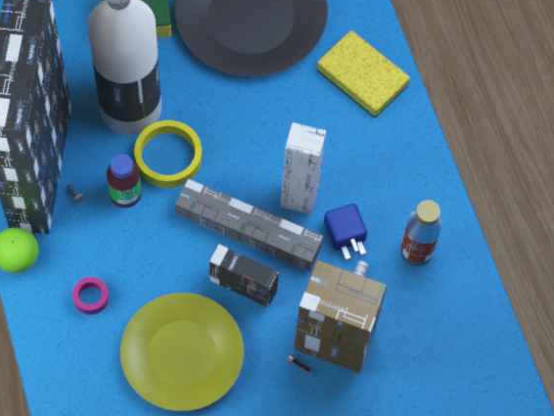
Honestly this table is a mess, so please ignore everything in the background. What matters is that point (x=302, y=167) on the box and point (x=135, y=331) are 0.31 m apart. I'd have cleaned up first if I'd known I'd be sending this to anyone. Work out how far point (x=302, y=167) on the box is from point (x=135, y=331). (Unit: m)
0.31 m

